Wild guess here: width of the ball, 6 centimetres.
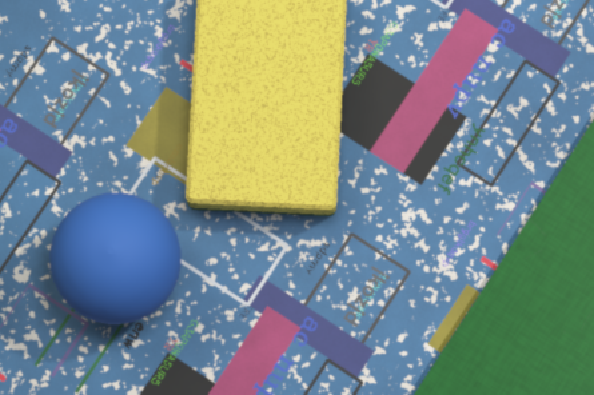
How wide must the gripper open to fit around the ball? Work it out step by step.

Distance ≈ 141.8 cm
Opposite edges: (69, 304), (161, 213)
Apparent size = √((161 - 69)² + (304 - 213)²) = 129 px
Focal length ≈ 2980 px
Real size = distance × apparent size / focal length = 141.8 × 129 / 2980 = 6.1 cm
